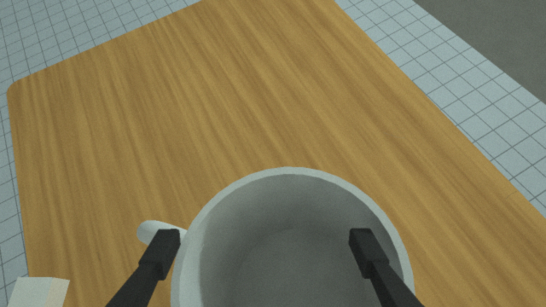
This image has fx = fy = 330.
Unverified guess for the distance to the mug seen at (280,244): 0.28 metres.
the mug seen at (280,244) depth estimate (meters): 0.2
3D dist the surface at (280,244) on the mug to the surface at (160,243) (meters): 0.1
